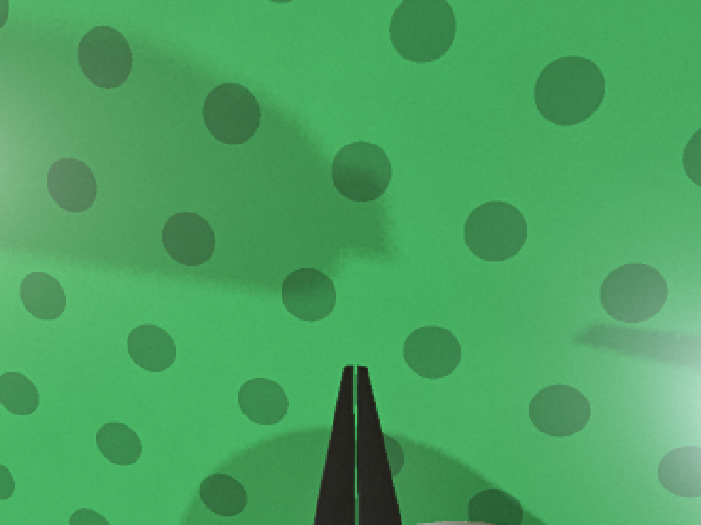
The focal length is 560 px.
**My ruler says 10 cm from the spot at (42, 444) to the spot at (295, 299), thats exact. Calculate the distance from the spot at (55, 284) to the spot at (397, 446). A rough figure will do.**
11 cm

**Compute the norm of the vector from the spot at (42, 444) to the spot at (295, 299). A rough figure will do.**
10 cm

